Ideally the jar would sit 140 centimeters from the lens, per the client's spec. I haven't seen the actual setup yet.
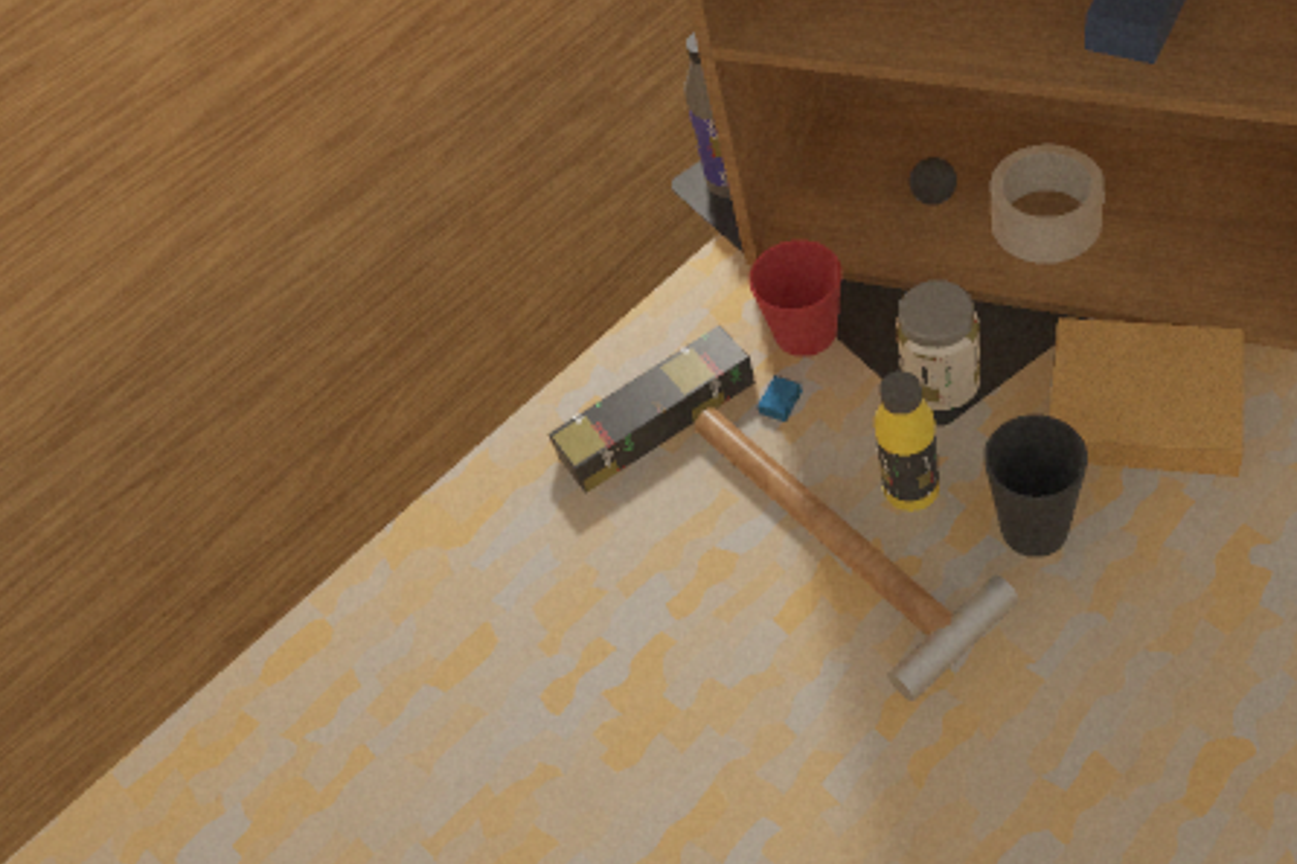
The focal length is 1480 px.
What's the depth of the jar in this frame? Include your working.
Actual span: about 10.6 cm
Edge pixels: (937, 280), (937, 408)
Apparent span = 408 - 280 = 128 px
Distance from the camera = focal length * actual span / apparent span = 1480 * 10.6 / 128 = 122.6 cm
